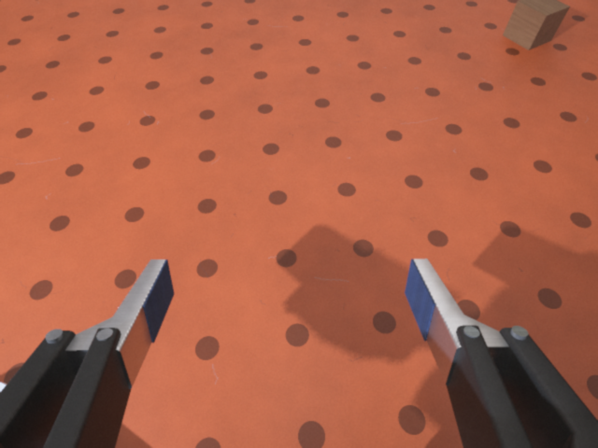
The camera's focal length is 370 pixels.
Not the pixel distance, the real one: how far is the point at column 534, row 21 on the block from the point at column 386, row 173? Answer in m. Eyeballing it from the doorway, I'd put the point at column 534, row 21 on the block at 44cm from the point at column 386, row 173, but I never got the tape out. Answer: About 0.21 metres
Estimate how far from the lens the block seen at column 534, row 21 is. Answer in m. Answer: About 0.318 metres
